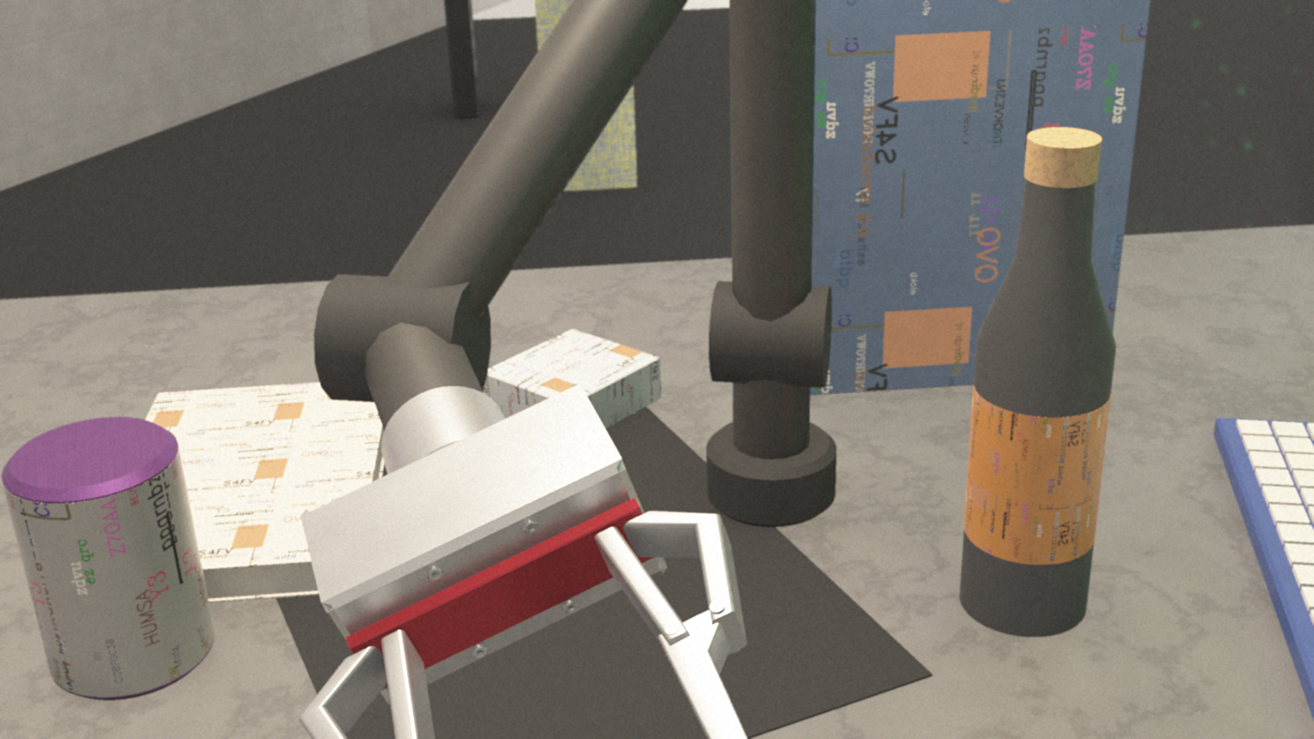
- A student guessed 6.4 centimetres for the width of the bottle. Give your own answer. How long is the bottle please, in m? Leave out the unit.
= 0.235
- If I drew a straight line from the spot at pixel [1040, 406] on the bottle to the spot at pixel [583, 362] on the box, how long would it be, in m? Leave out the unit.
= 0.342
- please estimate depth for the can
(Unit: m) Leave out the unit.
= 0.63
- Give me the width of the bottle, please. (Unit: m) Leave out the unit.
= 0.058
